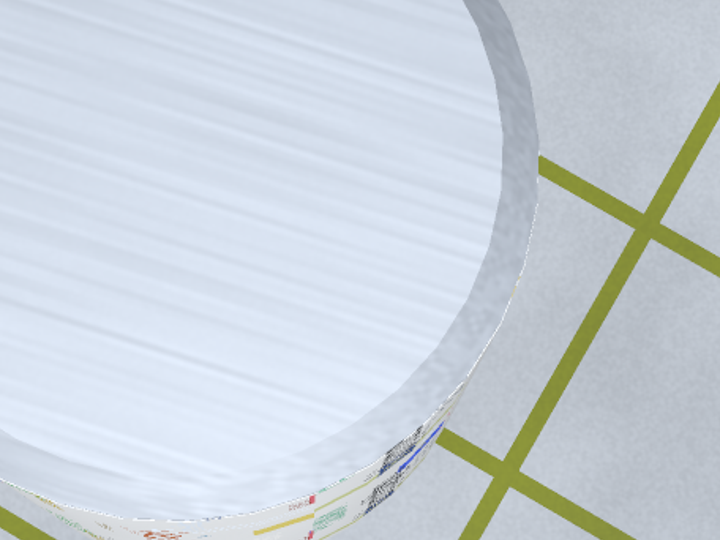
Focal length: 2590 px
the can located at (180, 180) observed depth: 26 cm
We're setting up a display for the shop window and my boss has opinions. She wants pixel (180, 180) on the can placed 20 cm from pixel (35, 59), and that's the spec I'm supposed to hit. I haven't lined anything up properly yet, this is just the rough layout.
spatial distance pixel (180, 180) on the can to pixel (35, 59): 2 cm
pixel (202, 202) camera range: 26 cm
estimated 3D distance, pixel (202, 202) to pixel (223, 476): 3 cm
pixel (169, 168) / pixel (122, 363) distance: 2 cm
